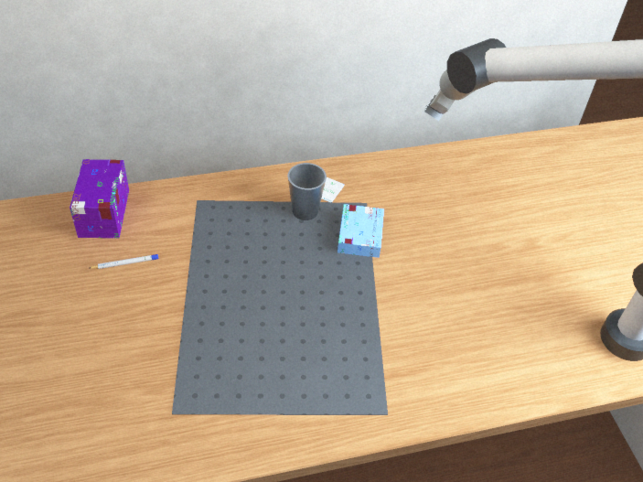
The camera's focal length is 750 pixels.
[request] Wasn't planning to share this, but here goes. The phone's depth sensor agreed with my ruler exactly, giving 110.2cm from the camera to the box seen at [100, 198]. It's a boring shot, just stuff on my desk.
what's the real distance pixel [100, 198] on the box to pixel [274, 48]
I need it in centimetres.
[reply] about 47.3 centimetres
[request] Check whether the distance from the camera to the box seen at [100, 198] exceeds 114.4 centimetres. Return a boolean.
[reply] false
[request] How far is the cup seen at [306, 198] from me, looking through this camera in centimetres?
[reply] about 113.9 centimetres
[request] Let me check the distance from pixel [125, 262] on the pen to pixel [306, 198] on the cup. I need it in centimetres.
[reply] about 28.5 centimetres
